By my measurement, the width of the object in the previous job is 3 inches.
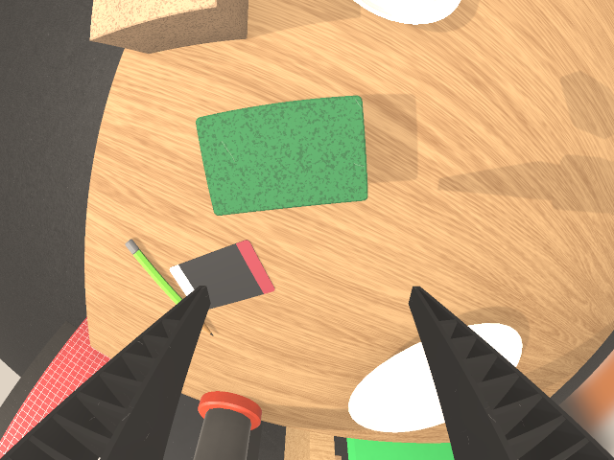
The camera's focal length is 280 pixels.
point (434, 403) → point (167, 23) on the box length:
20 inches.
